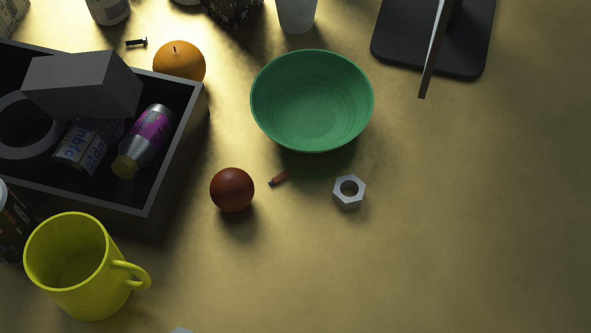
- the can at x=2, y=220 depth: 700 millimetres.
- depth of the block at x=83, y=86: 735 millimetres.
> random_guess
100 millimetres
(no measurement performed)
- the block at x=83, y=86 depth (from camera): 735 millimetres.
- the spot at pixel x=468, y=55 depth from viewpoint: 930 millimetres.
